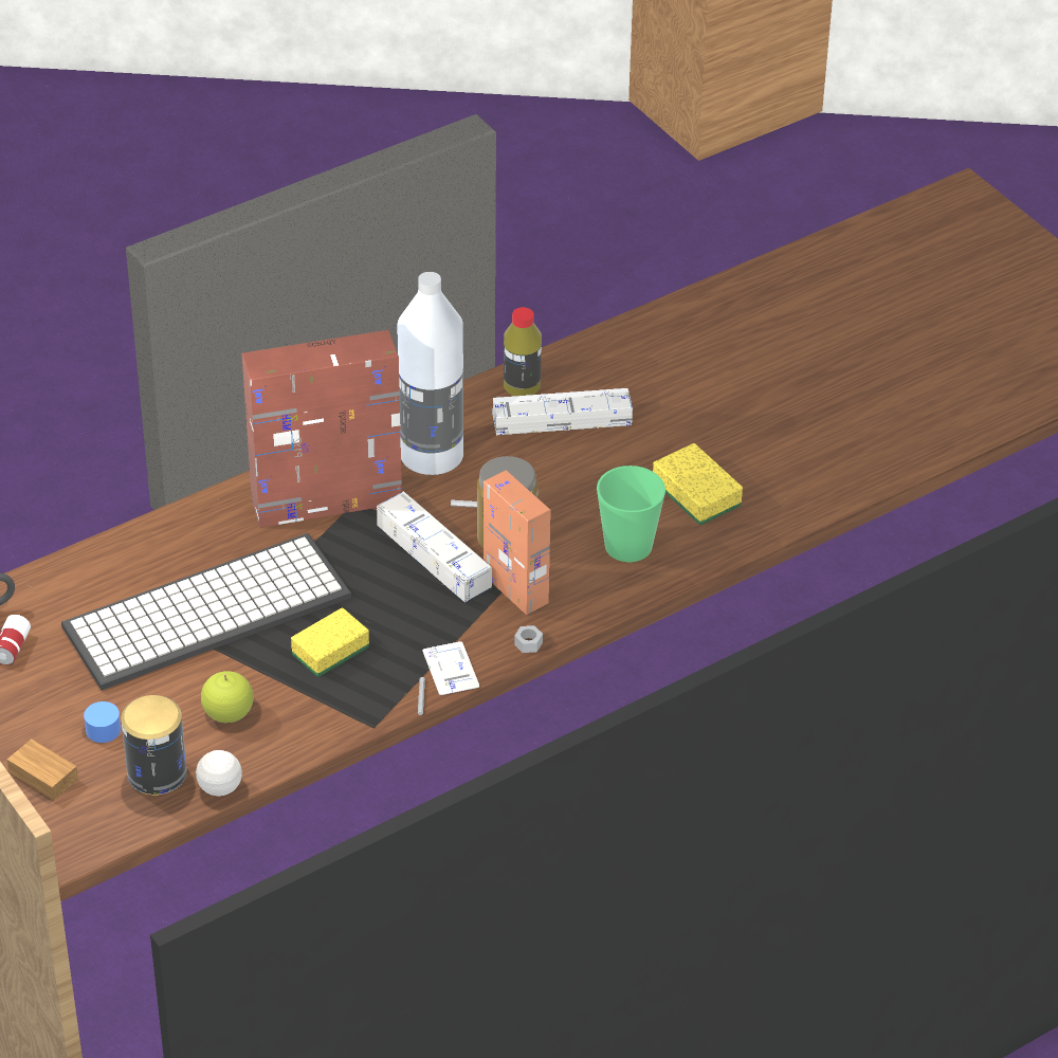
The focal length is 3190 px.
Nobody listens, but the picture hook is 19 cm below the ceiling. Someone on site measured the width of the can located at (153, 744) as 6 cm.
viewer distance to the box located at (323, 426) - 345 cm
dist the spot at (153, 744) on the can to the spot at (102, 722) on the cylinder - 12 cm
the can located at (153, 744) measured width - 6 cm
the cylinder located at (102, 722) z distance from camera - 327 cm
